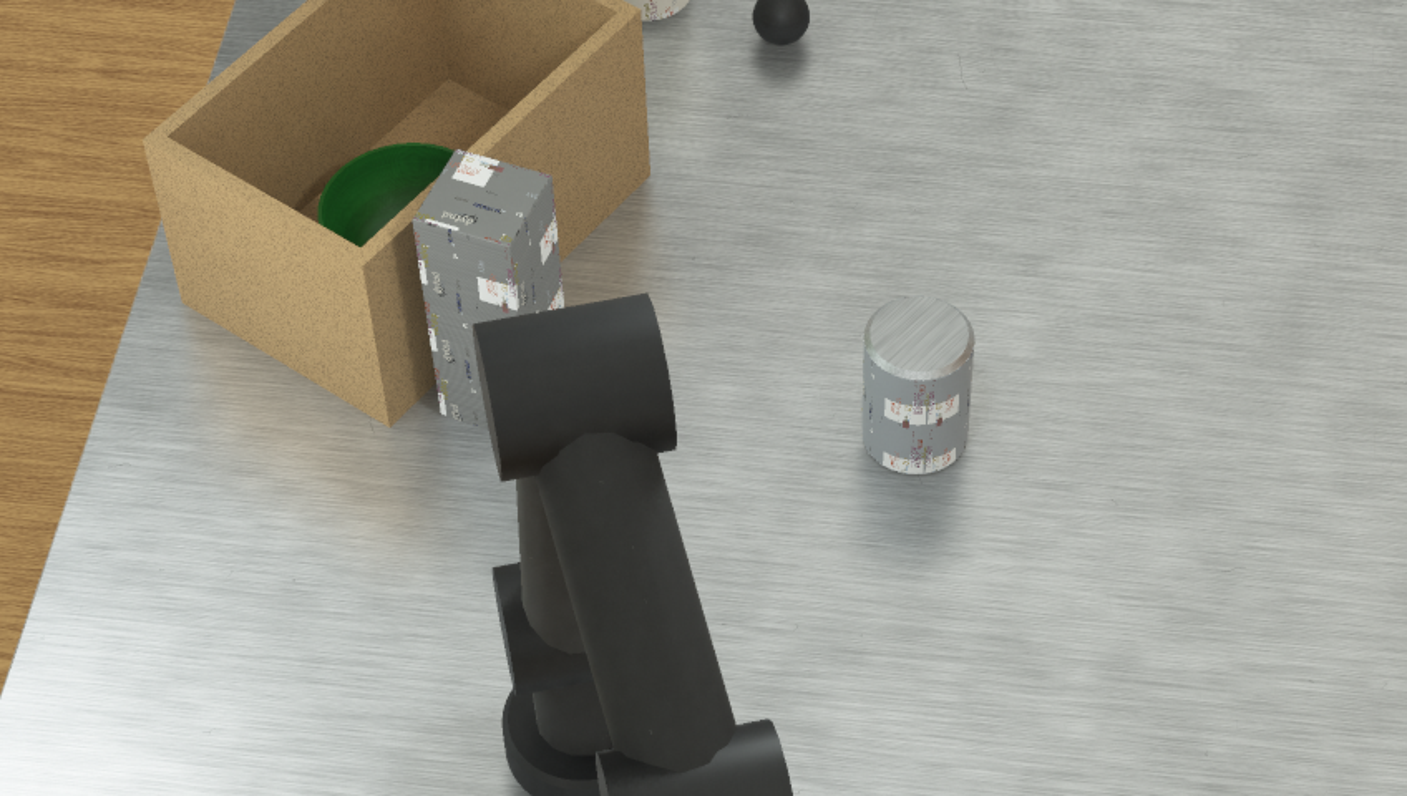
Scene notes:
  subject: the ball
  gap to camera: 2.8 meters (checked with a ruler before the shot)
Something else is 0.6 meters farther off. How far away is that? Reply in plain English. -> Going by the figure you gave, it's 3.4 meters.
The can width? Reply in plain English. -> 0.1 meters
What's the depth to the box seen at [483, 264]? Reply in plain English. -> Depth: 2.4 meters.
